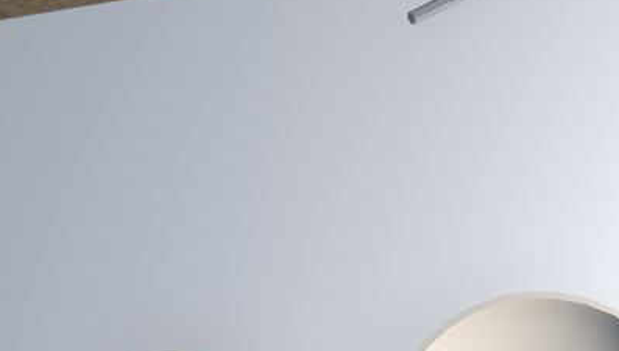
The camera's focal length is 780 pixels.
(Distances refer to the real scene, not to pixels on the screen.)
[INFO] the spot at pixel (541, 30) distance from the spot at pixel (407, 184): 11 cm
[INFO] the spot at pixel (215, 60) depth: 39 cm
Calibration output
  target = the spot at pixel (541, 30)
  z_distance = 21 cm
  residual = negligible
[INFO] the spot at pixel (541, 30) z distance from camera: 21 cm
